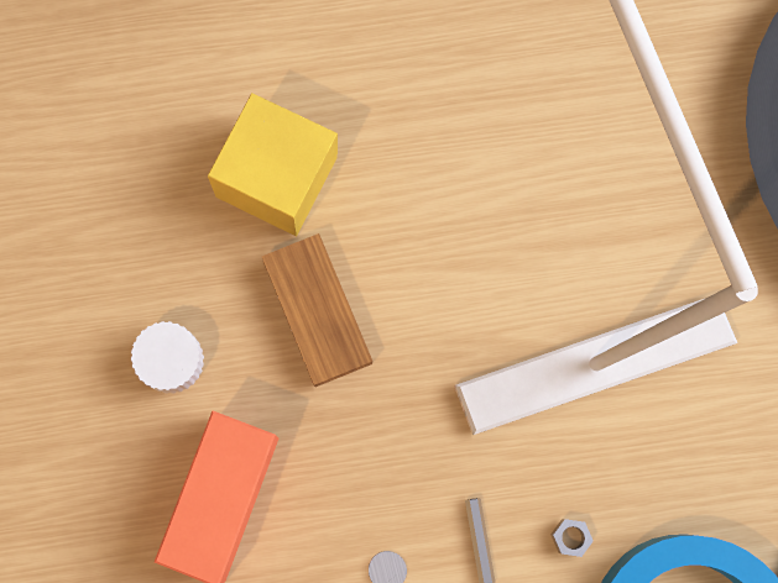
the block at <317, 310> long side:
8 cm.
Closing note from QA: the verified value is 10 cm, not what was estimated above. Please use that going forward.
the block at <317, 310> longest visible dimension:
10 cm.
